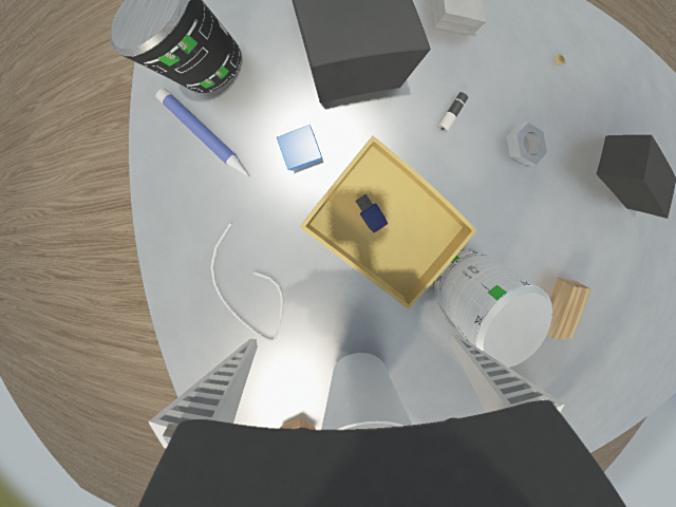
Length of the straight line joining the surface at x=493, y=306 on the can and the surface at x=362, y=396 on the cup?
13.3 cm.
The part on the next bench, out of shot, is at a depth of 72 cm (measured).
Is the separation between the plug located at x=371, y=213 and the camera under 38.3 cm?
Yes.
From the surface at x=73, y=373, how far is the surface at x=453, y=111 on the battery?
255.7 cm.
